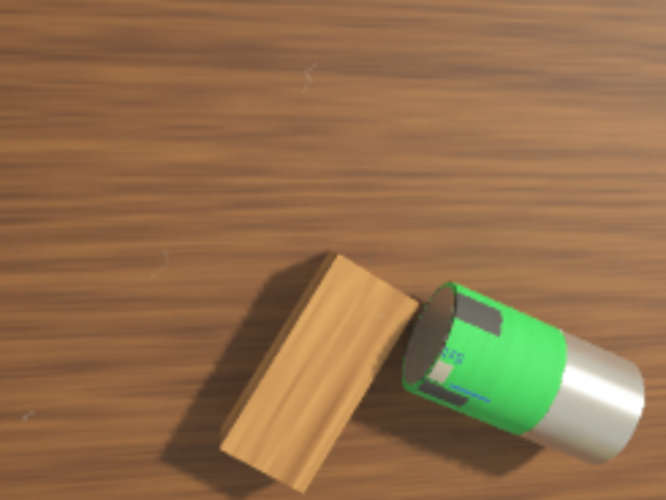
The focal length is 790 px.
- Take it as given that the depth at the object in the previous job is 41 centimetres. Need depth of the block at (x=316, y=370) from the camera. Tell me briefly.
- 21.5 centimetres from the camera.
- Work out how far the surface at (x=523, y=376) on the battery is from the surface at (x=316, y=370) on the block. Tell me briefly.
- They're about 5.6 centimetres apart.
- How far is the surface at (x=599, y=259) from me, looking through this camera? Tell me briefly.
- Estimated at 24.3 centimetres.
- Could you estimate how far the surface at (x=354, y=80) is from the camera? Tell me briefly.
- That's 22.9 centimetres.
